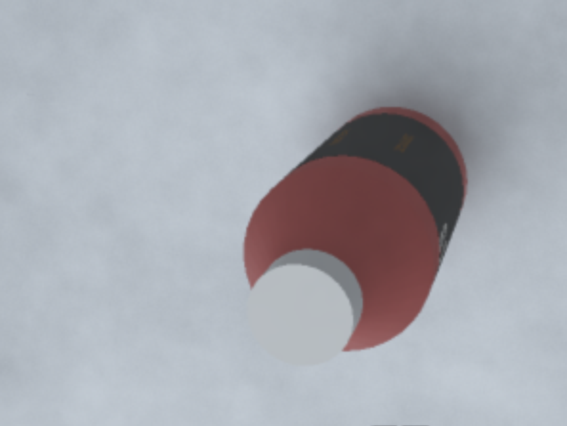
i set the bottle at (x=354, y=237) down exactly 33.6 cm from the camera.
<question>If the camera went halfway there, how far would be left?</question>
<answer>That comes to 16.8 cm.</answer>
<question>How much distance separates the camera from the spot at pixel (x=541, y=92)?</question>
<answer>The depth is 44.9 cm.</answer>
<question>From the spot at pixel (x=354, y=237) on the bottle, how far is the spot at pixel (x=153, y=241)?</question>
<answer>Straight line: 21.1 cm.</answer>
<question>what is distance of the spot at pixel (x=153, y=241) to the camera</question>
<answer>It's 52.6 cm away.</answer>
